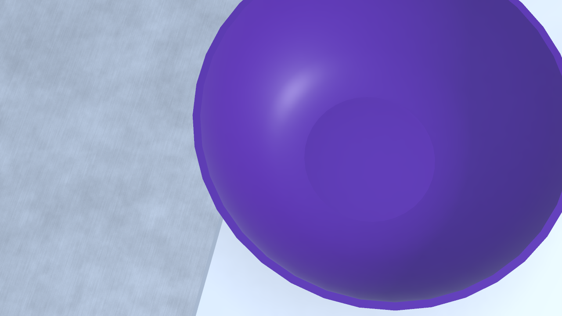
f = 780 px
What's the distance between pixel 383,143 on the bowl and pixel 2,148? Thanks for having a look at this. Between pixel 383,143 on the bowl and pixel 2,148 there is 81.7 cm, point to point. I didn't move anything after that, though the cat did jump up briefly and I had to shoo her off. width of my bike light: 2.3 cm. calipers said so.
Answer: 81.7 cm
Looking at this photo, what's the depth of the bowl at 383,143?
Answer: roughly 28.1 cm
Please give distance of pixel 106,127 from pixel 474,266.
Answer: roughly 82 cm
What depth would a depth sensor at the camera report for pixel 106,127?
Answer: roughly 100.7 cm
